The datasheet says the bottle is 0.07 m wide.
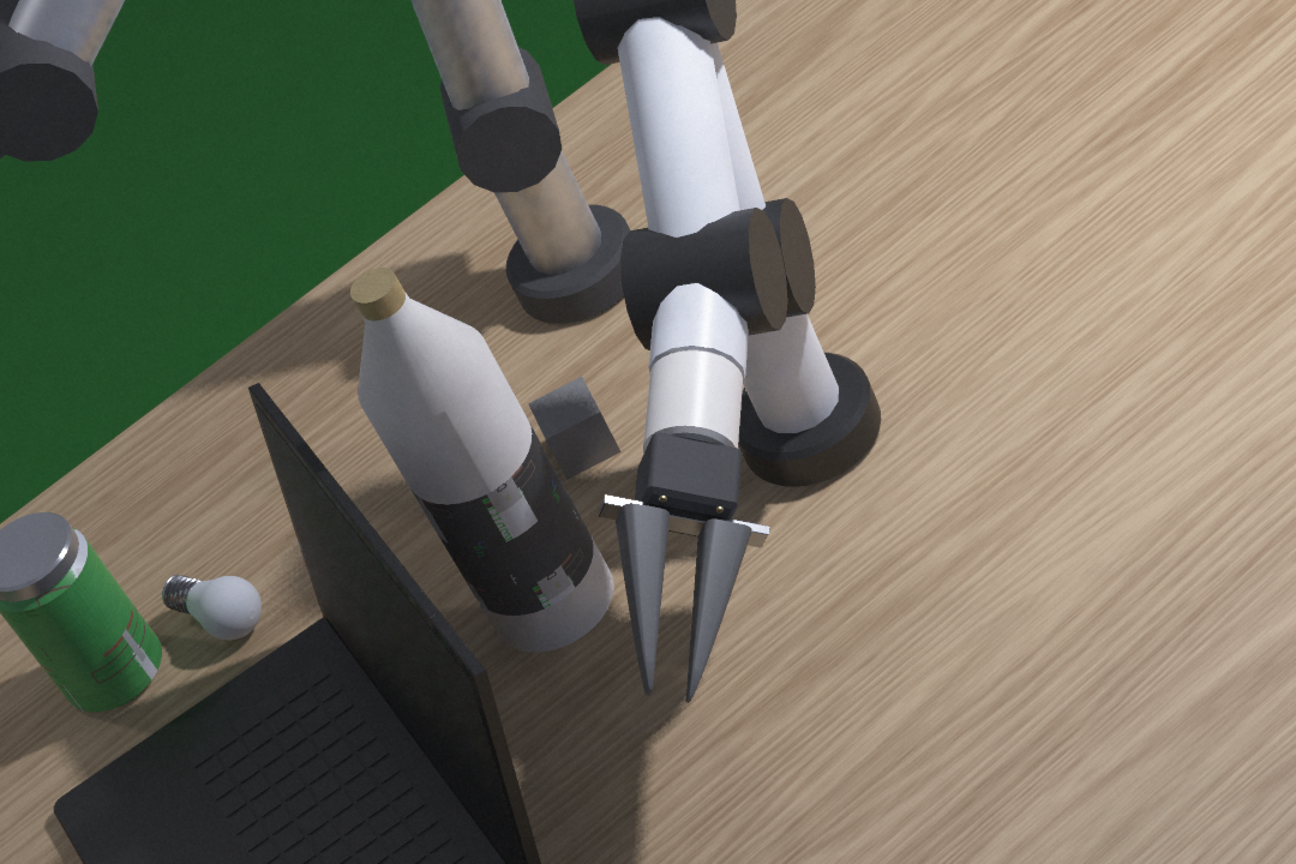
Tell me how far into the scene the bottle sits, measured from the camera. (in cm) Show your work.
Physical span ≈ 7.0 cm (as stated)
Endpoints: (412, 491), (528, 422)
Span in pixels = √((528 - 412)² + (491 - 422)²) = 135 px
Focal length ≈ 2990 px
Distance from the camera = focal length · physical span / span in pixels = 2990 · 7.0 / 135 = 155.0 cm
